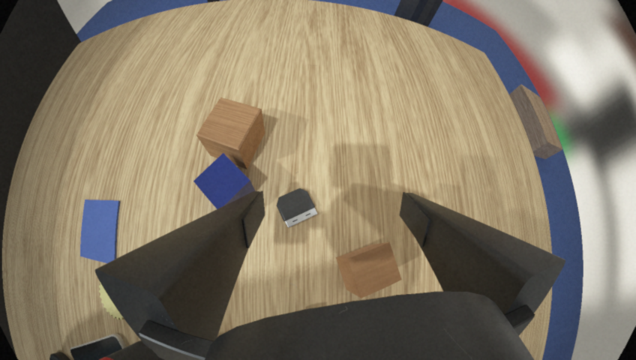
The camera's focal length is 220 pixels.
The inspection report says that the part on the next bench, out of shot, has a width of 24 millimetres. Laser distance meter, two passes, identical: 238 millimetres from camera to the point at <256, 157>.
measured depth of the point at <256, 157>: 238 millimetres
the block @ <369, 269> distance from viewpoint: 168 millimetres
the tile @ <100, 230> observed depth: 173 millimetres
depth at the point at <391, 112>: 287 millimetres
